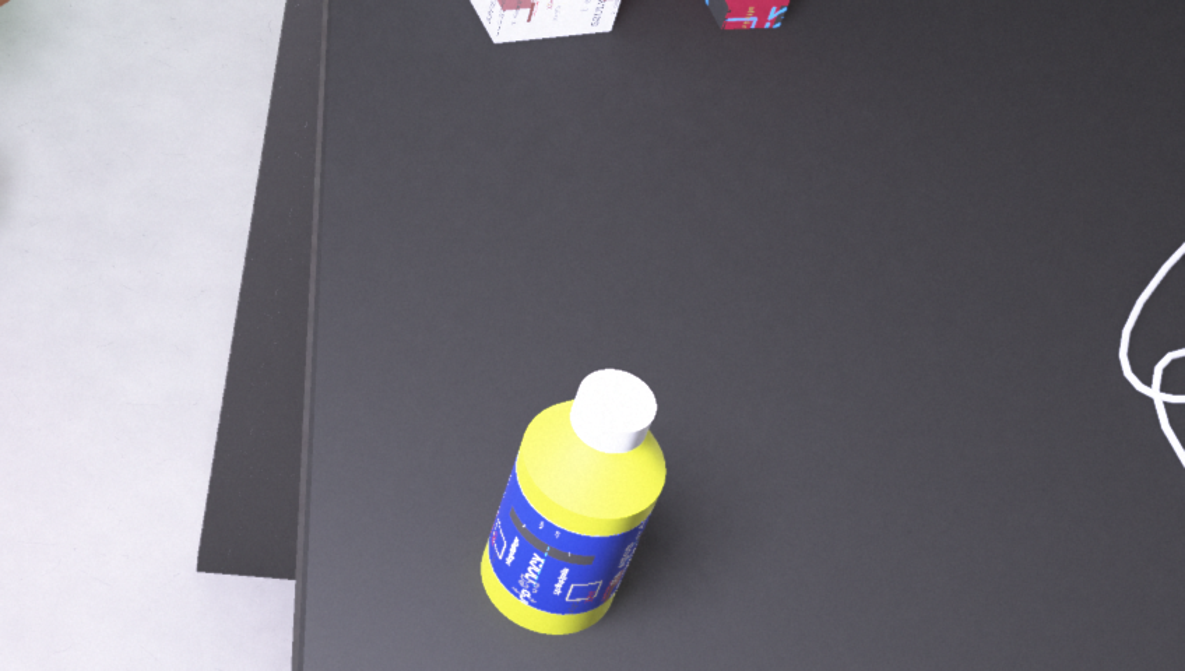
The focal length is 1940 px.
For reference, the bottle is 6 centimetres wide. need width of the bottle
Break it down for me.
True size: about 6.0 cm, as given
No estimate is needed, so the answer is 6.0 cm.
